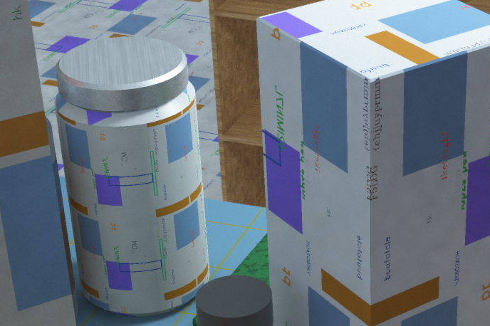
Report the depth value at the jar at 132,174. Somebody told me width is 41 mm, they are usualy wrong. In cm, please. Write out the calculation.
Real span ≈ 6.8 cm
Endpoints: (66, 185), (200, 166)
Span in pixels = sqrt((200 - 66)^2 + (185 - 166)^2) = 135 px
Focal length ≈ 1250 px
Depth = focal length * real span / span in pixels = 1250 * 6.8 / 135 = 63.0 cm
